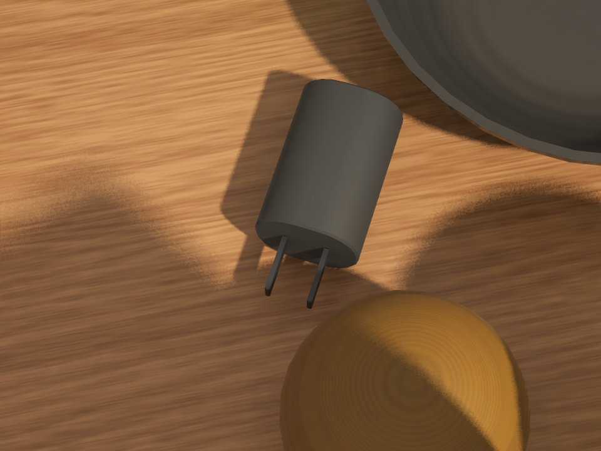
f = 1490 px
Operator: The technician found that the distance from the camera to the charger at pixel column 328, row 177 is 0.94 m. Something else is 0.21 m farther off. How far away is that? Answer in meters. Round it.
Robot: 1.15
